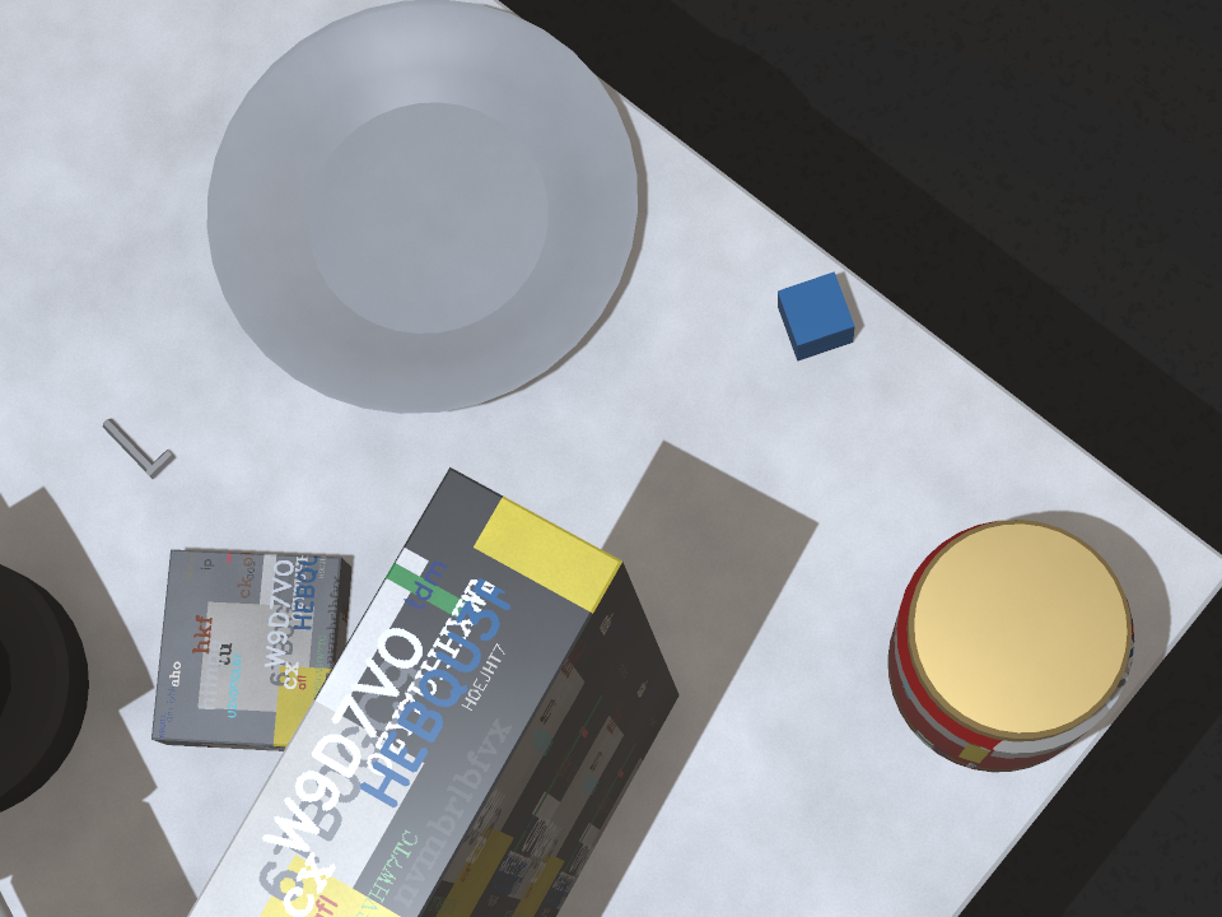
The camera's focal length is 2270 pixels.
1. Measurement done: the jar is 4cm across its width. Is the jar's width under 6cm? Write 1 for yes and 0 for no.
1
